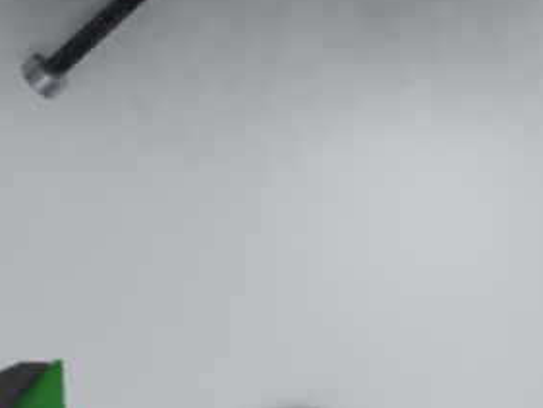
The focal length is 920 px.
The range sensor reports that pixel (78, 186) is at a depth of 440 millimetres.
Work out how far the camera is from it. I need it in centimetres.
44 centimetres.
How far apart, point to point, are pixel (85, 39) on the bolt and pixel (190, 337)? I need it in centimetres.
14.8 centimetres.
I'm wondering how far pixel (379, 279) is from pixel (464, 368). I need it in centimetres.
6.2 centimetres.
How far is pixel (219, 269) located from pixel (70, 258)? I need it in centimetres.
7 centimetres.
